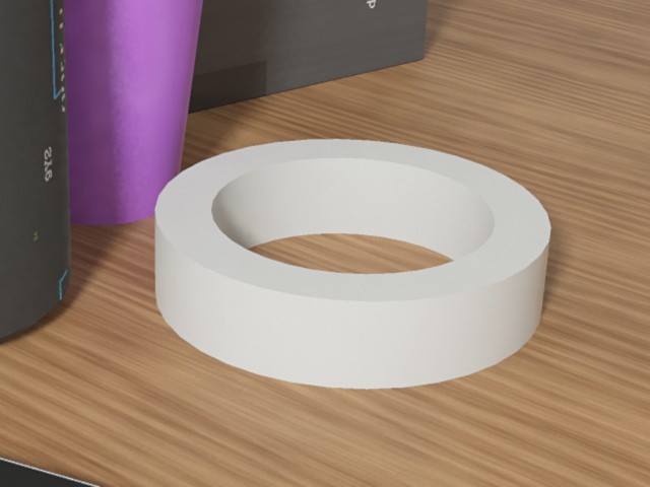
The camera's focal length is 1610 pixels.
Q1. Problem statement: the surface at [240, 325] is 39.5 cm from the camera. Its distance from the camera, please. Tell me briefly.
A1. It's 39.5 cm away.

